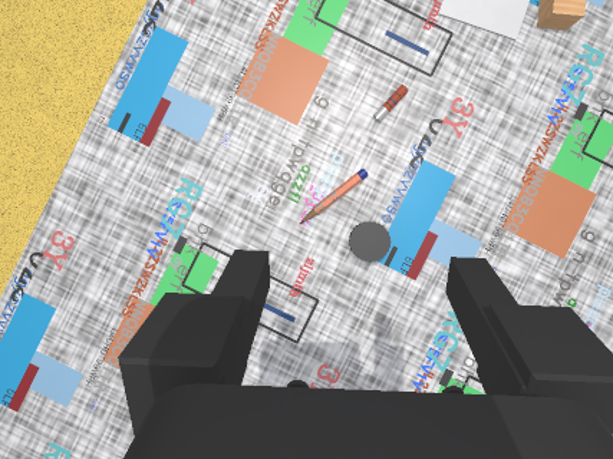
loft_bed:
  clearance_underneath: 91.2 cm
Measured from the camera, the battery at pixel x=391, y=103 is 42.7 cm away.
